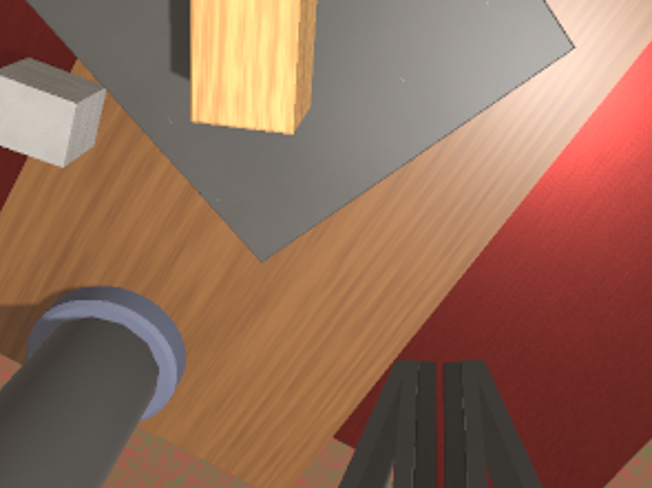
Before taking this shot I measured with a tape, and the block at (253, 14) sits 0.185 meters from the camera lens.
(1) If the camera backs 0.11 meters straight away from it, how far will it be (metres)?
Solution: 0.295 meters.
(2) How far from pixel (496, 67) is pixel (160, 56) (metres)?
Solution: Roughly 0.099 meters.
